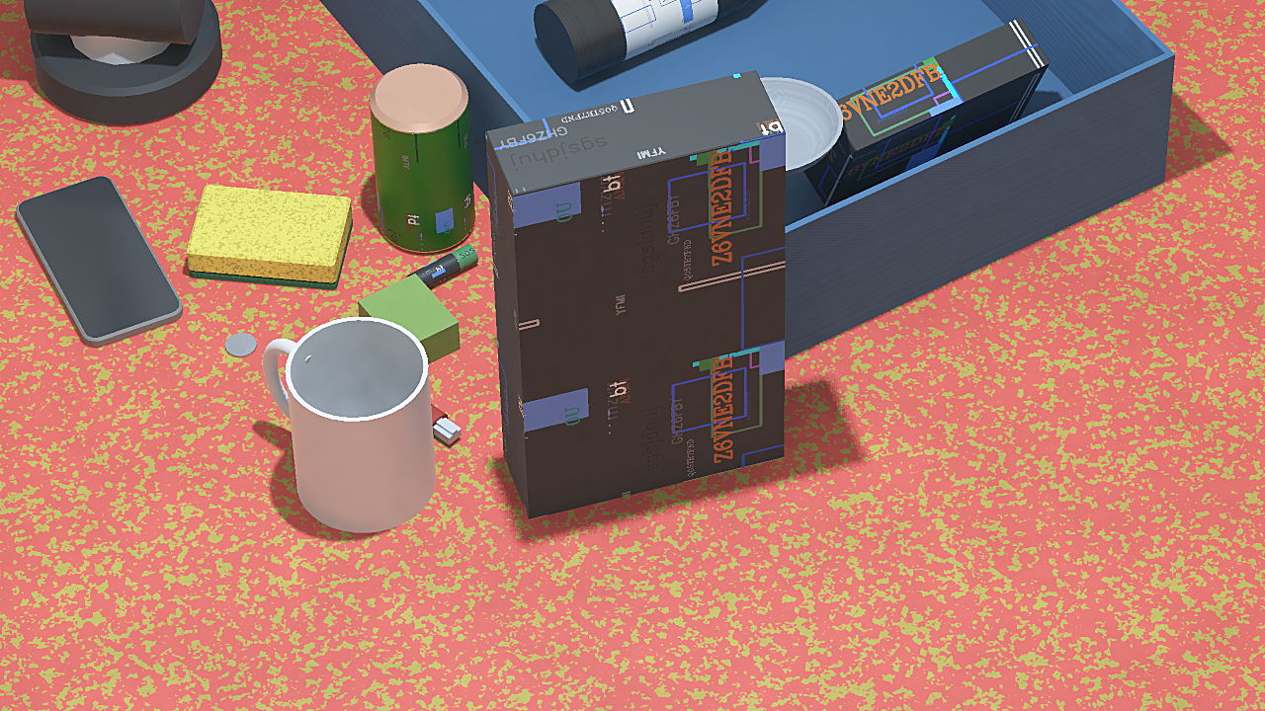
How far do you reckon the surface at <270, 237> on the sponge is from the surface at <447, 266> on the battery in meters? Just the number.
0.12
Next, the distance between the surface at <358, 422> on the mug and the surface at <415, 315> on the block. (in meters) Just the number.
0.19
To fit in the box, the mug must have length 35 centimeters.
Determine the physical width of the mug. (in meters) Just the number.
0.09
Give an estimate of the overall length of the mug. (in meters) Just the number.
0.14
